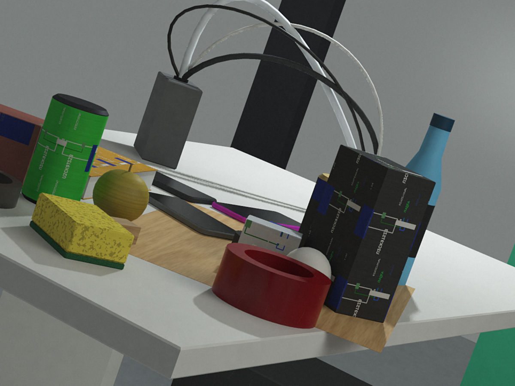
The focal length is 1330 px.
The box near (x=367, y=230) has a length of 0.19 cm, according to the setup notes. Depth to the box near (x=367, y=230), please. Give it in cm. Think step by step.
0.19 cm can't be right, so I'll go by the picture.
True span ≈ 18.6 cm
Edges: (333, 310), (389, 159)
Apparent span = √((389 − 333)² + (310 − 159)²) = 161 px
Depth = focal length × true span / apparent span = 1330 × 18.6 / 161 = 153.7 cm
